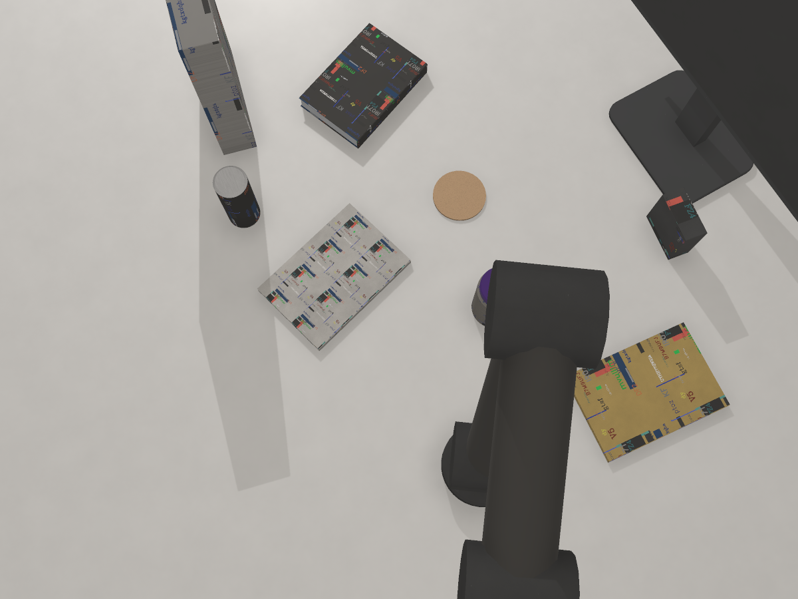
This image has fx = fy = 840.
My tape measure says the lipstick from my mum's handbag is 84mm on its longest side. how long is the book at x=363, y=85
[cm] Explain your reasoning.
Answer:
Depth ≈ 144.5 cm
Edge pixels: (326, 125), (399, 44)
Apparent size = √((399 - 326)² + (125 - 44)²) = 109 px
Real size = depth · apparent size / focal length = 144.5 · 109 / 840 = 18.8 cm
